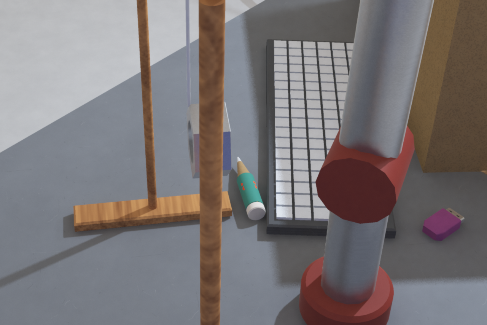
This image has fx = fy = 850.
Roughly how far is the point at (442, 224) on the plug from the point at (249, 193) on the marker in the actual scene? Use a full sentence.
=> The straight-line distance between the point at (442, 224) on the plug and the point at (249, 193) on the marker is 19.9 cm.
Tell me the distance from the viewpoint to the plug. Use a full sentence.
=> The depth of the plug is 86.7 cm.
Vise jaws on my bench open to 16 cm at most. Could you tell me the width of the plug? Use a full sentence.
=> The plug measures 2.7 cm across.
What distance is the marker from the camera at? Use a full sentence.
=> The marker sits 88.6 cm from the camera.
